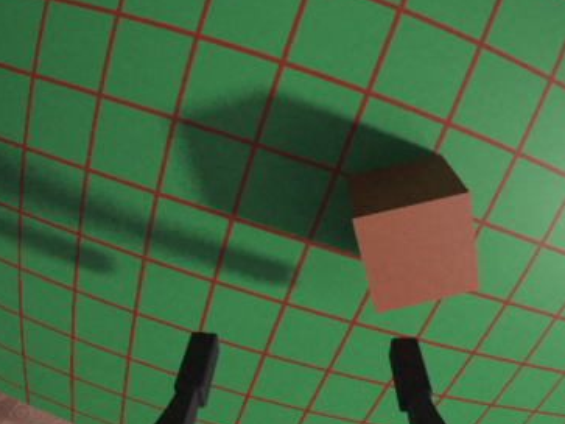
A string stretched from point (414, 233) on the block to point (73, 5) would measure 11.3 cm.
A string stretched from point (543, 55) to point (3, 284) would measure 20.6 cm.
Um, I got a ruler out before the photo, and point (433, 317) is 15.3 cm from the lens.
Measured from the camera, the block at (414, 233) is 10.8 cm away.
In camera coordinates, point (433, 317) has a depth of 15.3 cm.
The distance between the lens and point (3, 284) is 16.3 cm.
